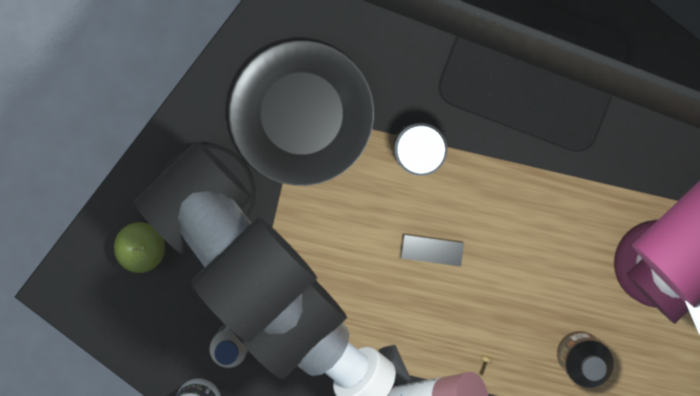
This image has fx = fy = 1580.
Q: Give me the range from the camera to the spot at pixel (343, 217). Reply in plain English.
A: Around 210 cm.
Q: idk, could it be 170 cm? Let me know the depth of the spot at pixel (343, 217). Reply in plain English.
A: The camera is 210 cm from the spot at pixel (343, 217).
